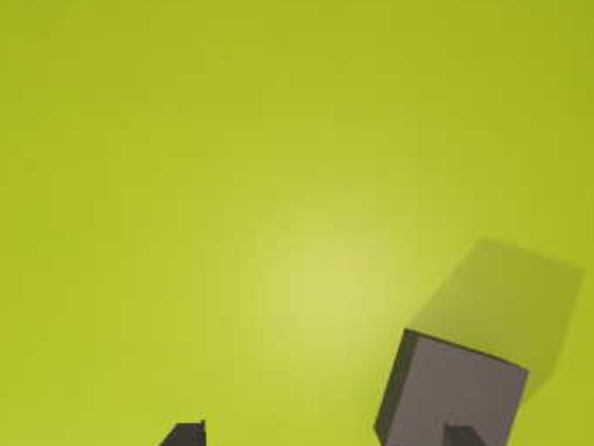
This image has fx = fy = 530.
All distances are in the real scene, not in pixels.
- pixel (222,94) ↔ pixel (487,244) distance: 13.8 cm
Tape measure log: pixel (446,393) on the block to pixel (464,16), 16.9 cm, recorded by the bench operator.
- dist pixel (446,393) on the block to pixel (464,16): 16.9 cm
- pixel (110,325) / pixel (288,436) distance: 9.3 cm
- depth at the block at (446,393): 20.3 cm
